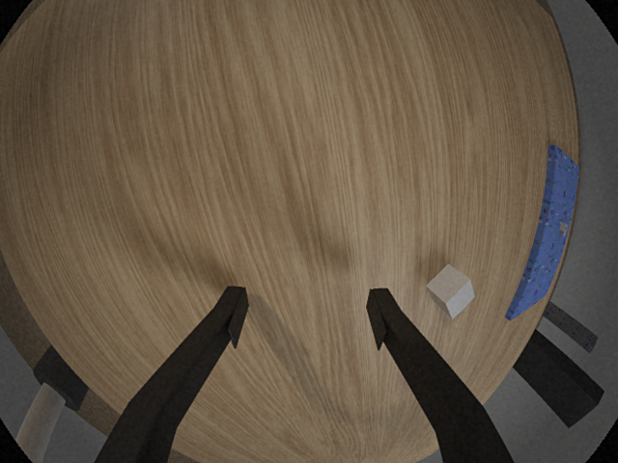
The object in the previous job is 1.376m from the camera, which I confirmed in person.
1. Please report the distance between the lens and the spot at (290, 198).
Approximately 0.105m.
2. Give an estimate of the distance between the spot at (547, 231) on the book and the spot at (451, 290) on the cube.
Approximately 0.195m.
